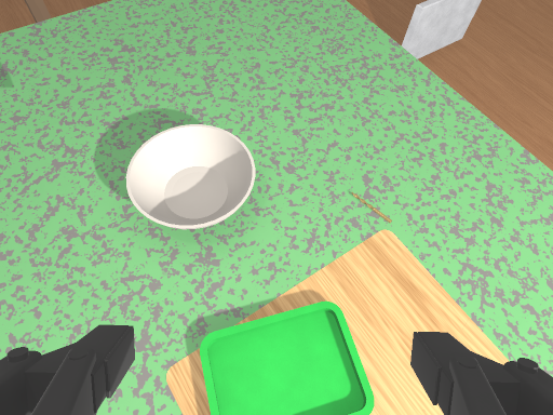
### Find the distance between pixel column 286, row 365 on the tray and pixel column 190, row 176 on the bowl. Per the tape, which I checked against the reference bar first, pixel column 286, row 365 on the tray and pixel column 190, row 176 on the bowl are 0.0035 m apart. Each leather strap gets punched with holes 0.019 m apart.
It looks closer to 0.216 m, so I'd double-check that 0.0035 m.

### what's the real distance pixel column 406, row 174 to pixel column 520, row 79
1.671 m

